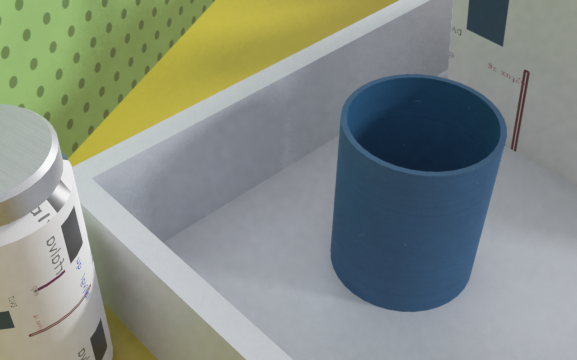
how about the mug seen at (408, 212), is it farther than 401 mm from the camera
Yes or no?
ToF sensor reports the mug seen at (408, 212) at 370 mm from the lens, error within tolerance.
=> No
